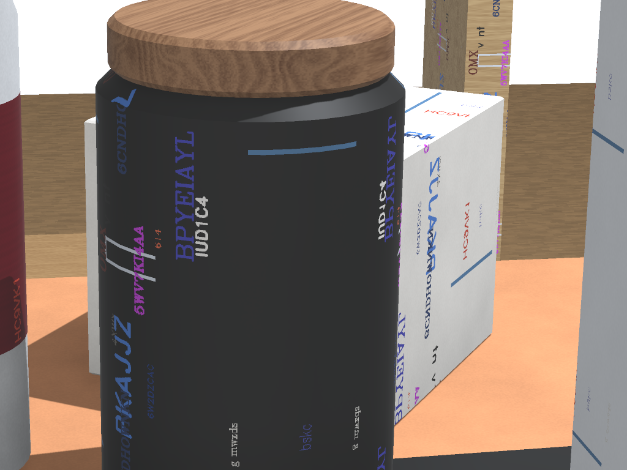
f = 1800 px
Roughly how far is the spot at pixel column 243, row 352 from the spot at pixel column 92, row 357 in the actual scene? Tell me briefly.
I get 0.155 m.

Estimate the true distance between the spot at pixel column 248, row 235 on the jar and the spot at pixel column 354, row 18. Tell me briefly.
approx 0.072 m

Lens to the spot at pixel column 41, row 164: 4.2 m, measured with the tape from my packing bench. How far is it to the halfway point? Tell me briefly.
That would be 2.1 m.

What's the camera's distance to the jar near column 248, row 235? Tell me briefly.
0.471 m.

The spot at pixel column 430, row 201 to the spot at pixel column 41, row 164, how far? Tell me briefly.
Straight line: 3.677 m.

